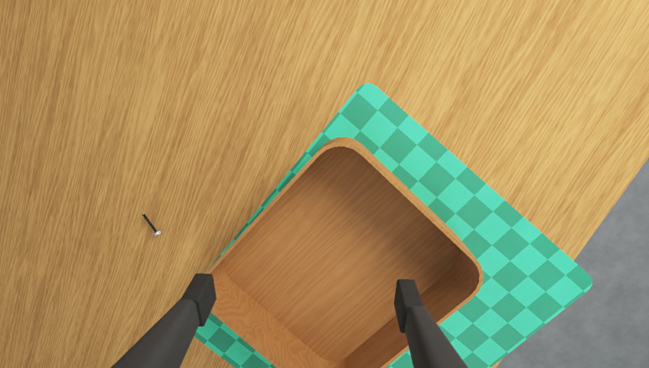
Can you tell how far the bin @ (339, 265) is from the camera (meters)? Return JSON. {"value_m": 0.312}
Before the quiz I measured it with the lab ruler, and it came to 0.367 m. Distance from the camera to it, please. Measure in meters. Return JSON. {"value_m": 0.367}
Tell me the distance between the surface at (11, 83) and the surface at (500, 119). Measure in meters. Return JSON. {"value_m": 0.53}
